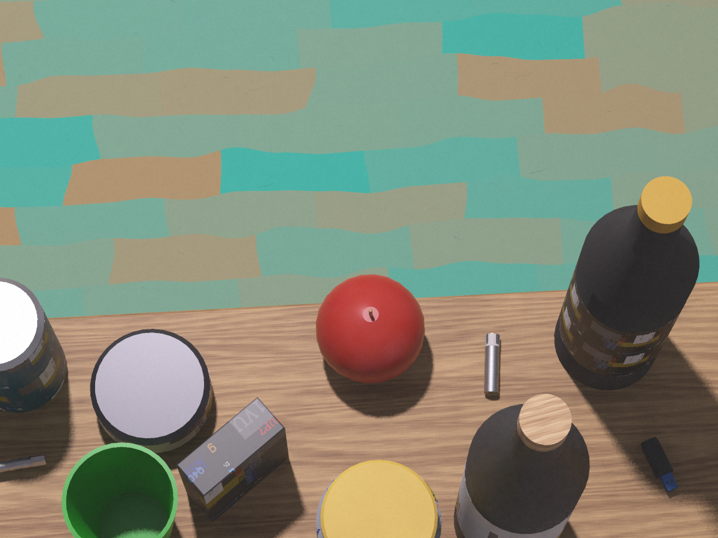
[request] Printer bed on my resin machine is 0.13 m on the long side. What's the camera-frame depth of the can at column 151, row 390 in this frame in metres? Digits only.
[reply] 1.45
